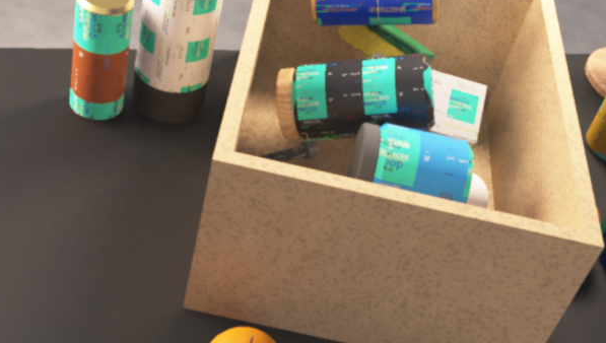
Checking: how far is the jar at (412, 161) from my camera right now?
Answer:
Maybe 79.9 cm.
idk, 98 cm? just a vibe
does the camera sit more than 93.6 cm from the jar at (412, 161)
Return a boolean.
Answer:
false
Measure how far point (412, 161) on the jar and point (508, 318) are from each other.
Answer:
Looks like 15 cm.
